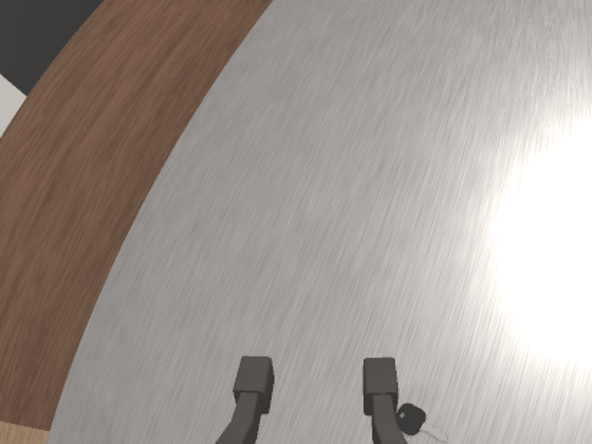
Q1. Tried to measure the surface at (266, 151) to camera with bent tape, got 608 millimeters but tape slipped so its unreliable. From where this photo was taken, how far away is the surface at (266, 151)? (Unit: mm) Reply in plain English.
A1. Its depth is about 501 millimeters.

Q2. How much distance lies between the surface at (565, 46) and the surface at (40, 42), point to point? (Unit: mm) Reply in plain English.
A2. Looks like 1946 millimeters.

